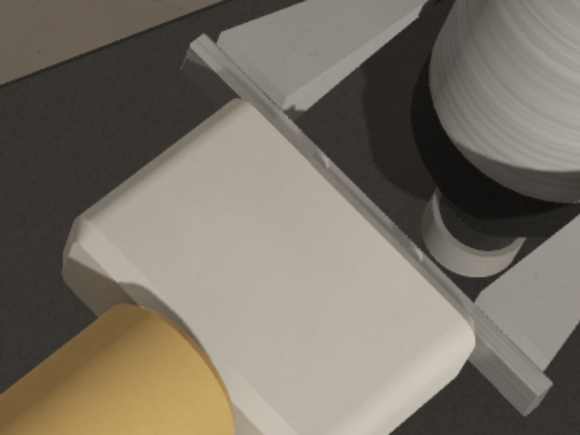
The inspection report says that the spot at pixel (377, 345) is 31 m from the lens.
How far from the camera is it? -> I think there's been a mix-up: it looks like 30.8 in, not 31 m.
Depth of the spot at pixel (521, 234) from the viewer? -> about 34.4 in
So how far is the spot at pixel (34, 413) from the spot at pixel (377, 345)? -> about 3.5 in
